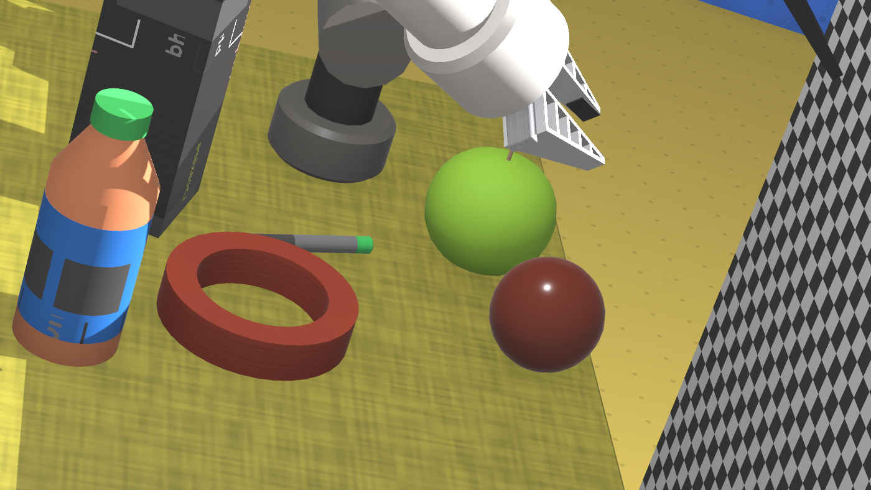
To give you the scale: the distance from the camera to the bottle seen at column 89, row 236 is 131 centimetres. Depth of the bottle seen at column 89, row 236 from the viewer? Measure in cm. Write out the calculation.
Depth = 131.0 cm, as given
There's nothing to calculate: the depth is 131.0 cm.
